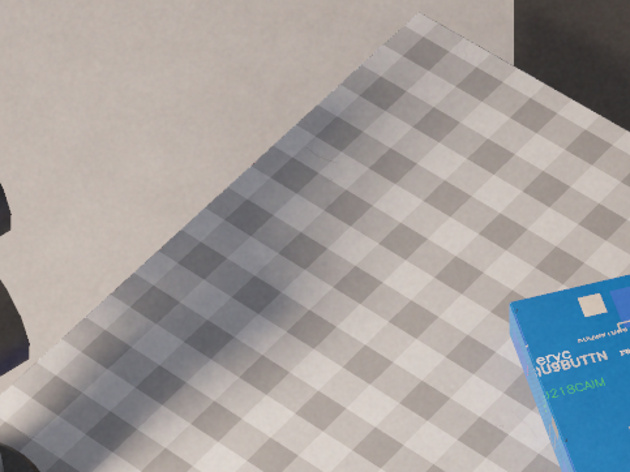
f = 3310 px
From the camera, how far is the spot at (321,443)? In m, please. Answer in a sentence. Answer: The distance from the camera to the spot at (321,443) is 2.02 meters.
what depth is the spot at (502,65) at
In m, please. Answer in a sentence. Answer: The distance from the camera to the spot at (502,65) is 2.22 meters.
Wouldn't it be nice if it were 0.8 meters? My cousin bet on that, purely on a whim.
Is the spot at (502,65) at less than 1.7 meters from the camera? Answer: No.
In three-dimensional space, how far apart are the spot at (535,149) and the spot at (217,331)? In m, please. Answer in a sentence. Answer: The Euclidean distance from the spot at (535,149) to the spot at (217,331) measures 0.25 meters.
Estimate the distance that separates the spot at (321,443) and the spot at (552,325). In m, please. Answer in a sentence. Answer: A string stretched from the spot at (321,443) to the spot at (552,325) would measure 0.16 meters.
